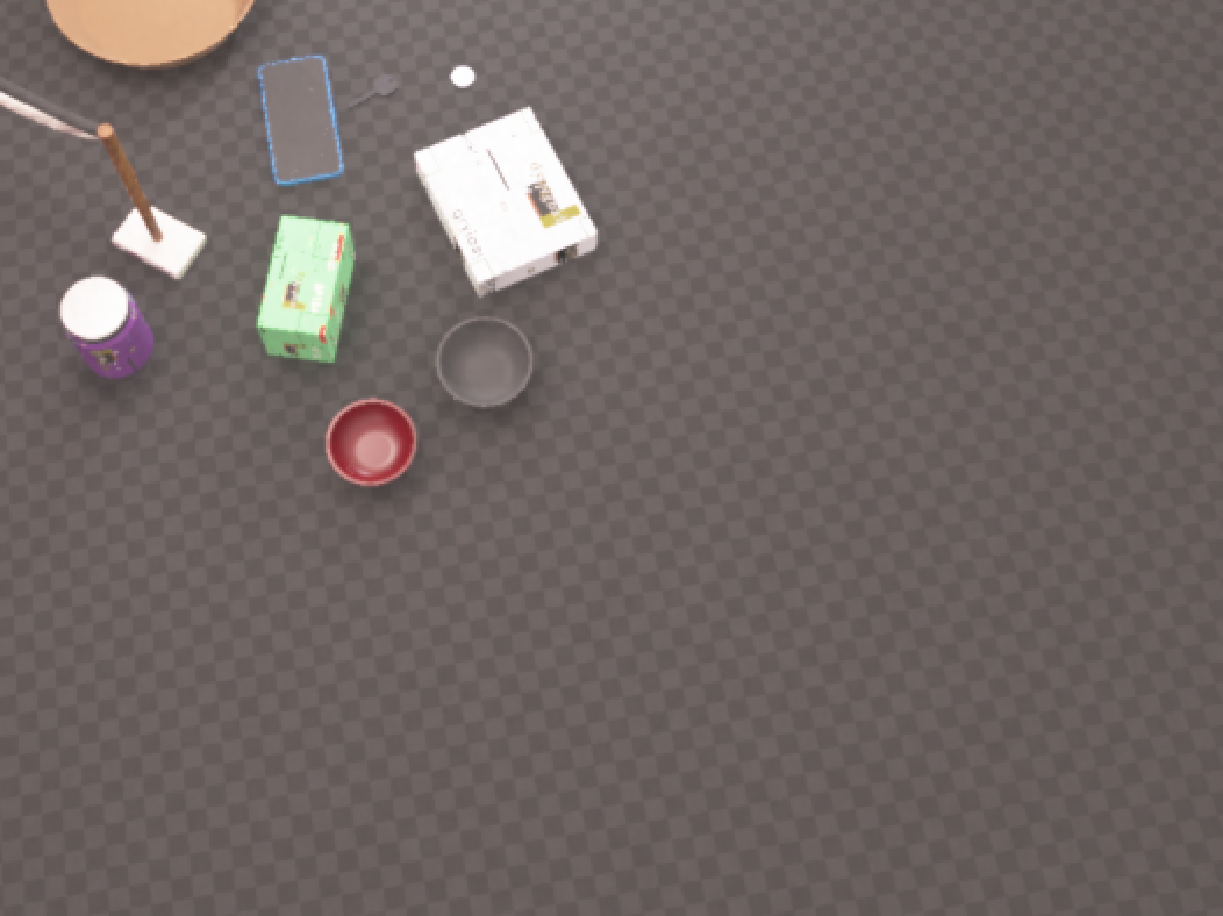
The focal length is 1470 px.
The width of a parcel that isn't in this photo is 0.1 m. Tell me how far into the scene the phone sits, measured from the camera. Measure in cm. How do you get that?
Physical size ~ 7.0 cm
Edge pixels: (268, 126), (332, 115)
Size in the image = sqrt((332 - 268)**2 + (126 - 115)**2) = 65 px
Distance from the camera = focal length * physical size / size in the image = 1470 * 7.0 / 65 = 158.3 cm
